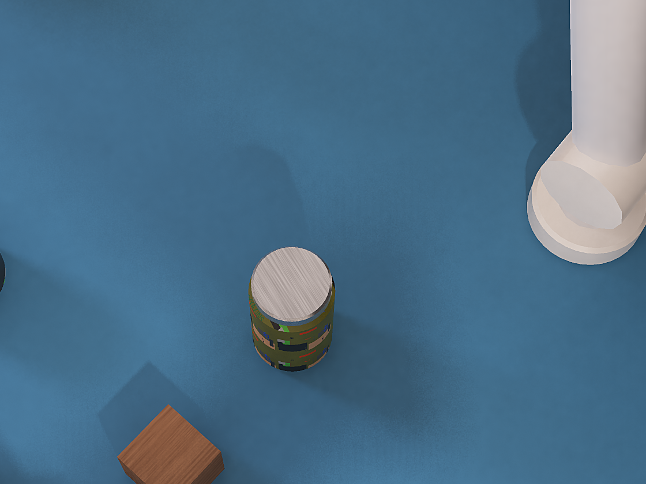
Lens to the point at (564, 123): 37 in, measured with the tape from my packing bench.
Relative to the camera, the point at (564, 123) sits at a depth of 37 in.
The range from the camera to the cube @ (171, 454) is 32 in.
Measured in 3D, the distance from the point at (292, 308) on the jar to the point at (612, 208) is 8 in.
